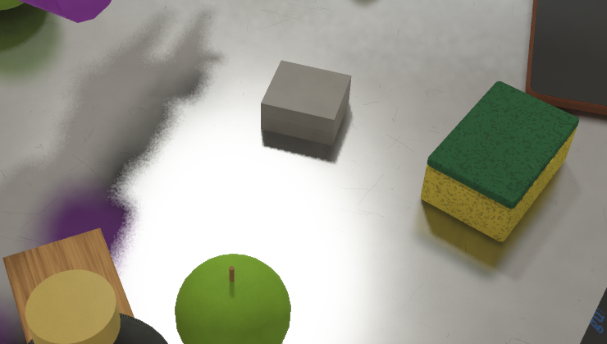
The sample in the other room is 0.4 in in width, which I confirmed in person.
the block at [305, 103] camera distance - 23.6 in.
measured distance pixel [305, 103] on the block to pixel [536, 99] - 5.9 in.
